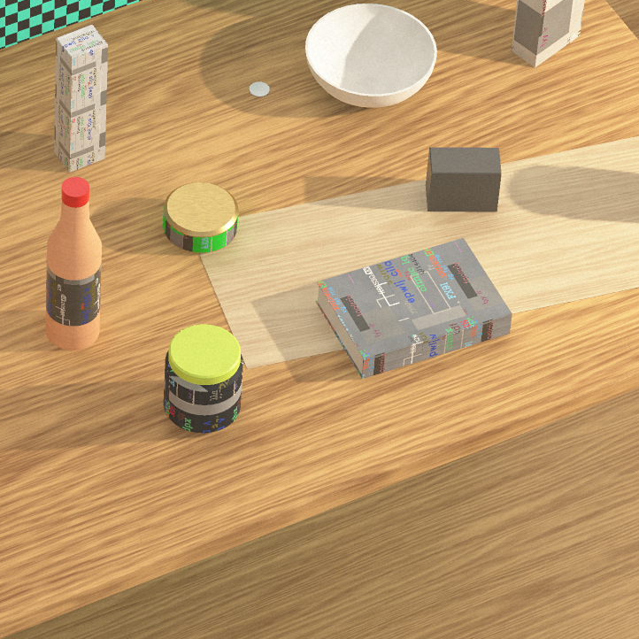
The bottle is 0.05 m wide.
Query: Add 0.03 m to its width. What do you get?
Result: 0.08 m
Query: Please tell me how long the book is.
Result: ~0.16 m
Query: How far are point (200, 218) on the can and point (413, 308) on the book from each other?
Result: ~0.23 m
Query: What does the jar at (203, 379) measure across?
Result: ~0.07 m
